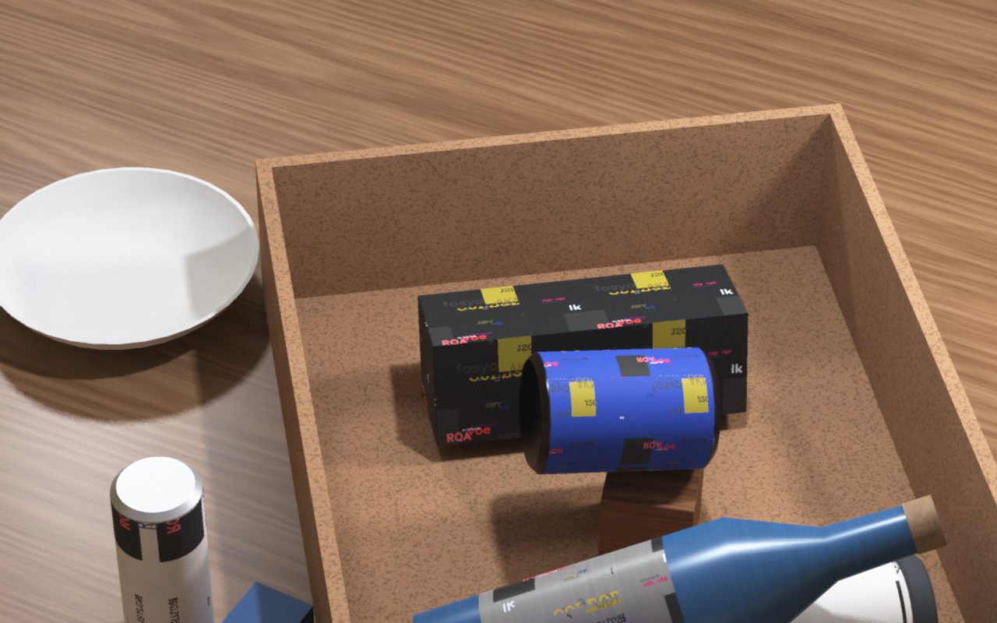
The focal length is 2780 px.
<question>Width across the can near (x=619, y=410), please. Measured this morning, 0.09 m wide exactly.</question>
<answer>0.09 m</answer>
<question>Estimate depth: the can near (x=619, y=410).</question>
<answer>2.04 m</answer>
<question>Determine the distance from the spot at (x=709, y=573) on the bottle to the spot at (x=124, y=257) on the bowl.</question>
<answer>0.72 m</answer>
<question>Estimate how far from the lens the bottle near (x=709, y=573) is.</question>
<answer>1.9 m</answer>
